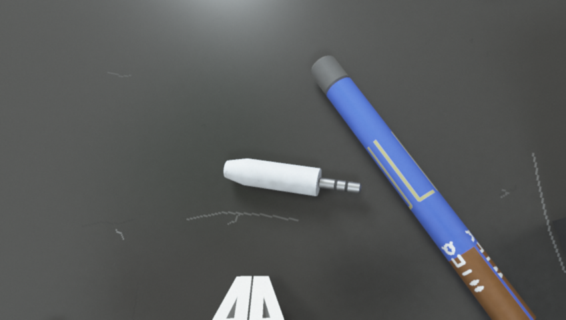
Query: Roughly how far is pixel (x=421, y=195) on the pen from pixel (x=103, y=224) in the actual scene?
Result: 4.5 inches.
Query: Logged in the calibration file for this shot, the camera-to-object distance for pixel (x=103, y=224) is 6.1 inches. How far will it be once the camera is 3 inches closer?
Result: 3.1 inches.
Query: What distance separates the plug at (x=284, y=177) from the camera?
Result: 5.4 inches.
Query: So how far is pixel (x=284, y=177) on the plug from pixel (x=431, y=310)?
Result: 2.4 inches.
